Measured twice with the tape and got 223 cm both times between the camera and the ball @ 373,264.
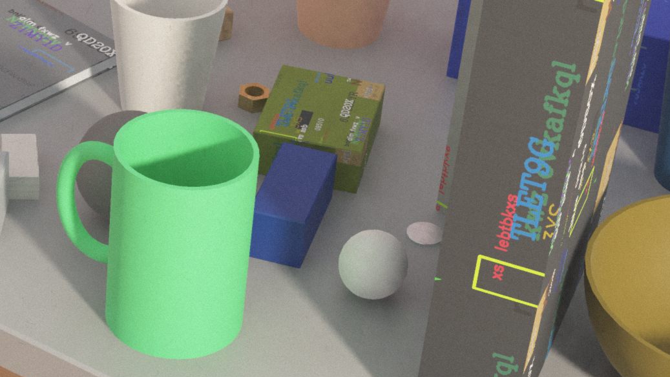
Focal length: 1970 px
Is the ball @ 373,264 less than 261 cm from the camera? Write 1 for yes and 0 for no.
1

